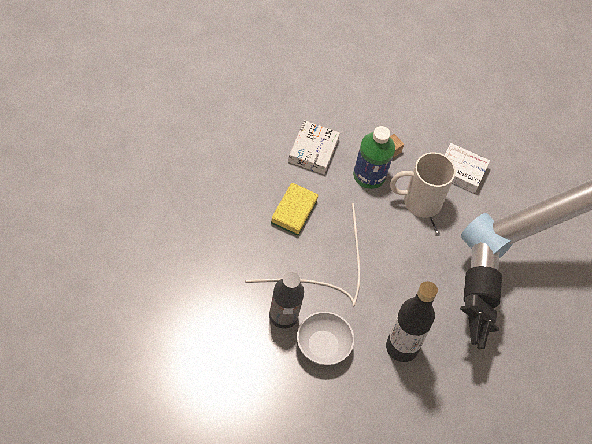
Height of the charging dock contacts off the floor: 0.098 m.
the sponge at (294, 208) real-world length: 0.09 m
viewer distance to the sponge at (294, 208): 2.18 m
